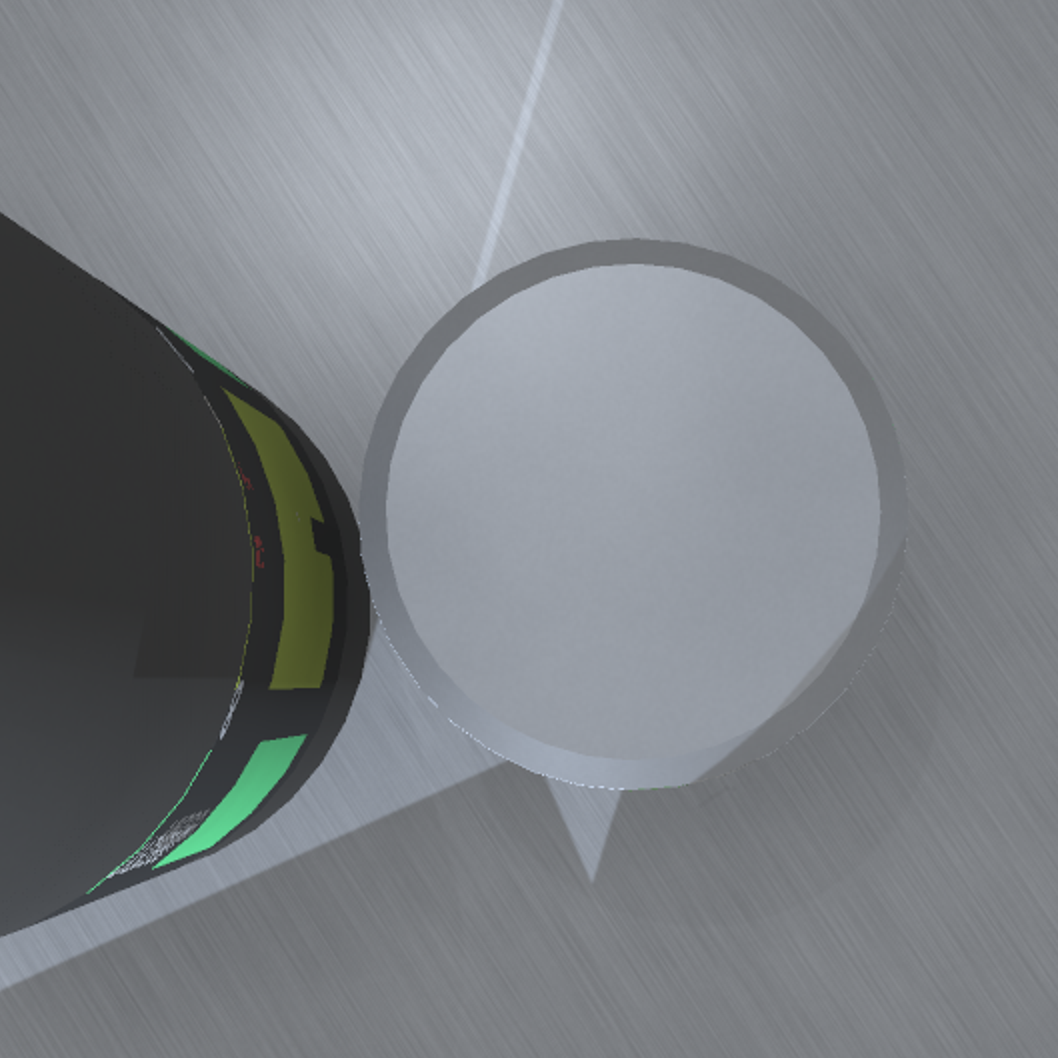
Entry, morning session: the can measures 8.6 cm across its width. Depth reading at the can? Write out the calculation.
True span ≈ 8.6 cm, as given
Opposite edges: (439, 321), (827, 709)
Span in the image = sqrt((827 - 439)^2 + (709 - 321)^2) = 549 px
Focal length ≈ 3240 px
Distance from the camera = focal length * true span / span in the image = 3240 * 8.6 / 549 = 50.8 cm
